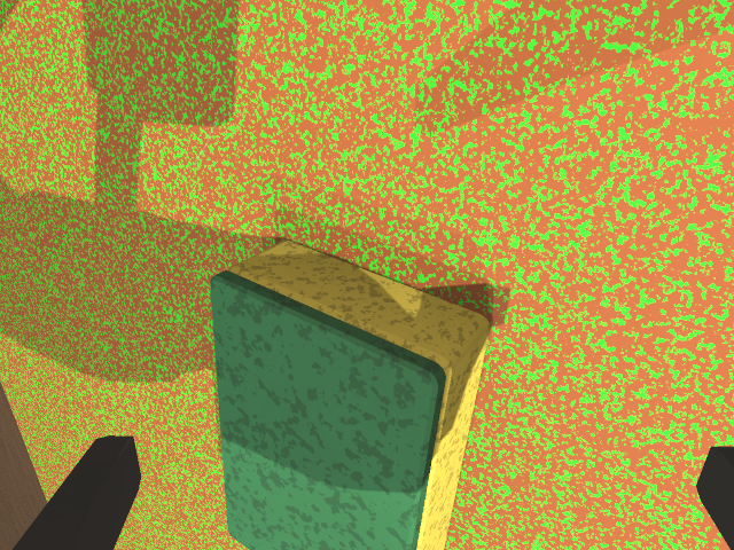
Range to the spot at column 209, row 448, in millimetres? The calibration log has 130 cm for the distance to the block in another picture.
roughly 271 mm

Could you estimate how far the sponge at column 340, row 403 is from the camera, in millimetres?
roughly 154 mm

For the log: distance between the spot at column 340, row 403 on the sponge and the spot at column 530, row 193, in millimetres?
roughly 72 mm

